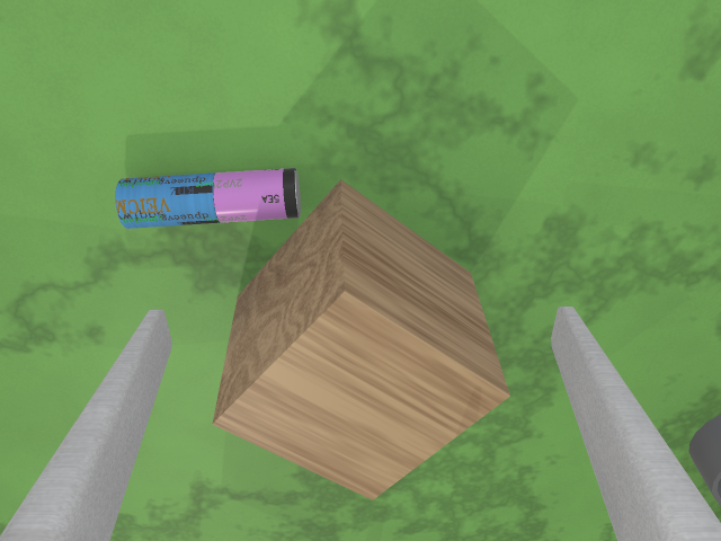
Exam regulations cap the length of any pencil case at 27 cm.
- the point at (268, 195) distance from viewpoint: 17 cm
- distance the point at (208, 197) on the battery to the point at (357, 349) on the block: 6 cm
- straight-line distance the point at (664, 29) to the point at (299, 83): 10 cm
